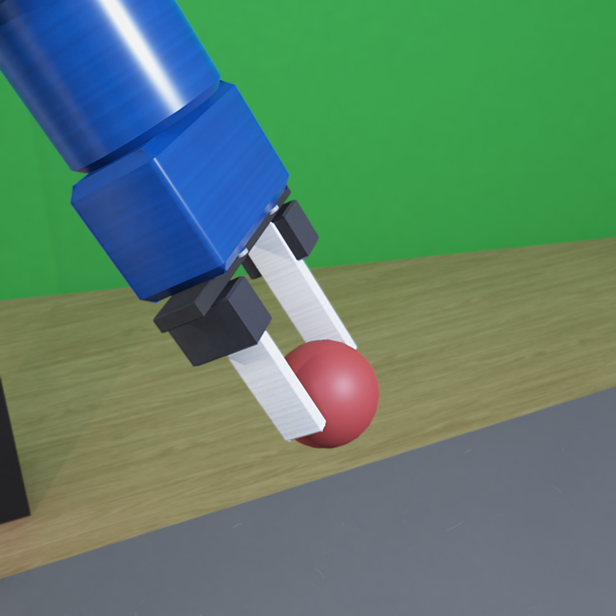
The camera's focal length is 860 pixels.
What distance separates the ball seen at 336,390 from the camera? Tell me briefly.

I'd estimate 31.7 centimeters.

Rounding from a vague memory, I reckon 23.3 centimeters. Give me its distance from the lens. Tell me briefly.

The depth is 31.7 centimeters.

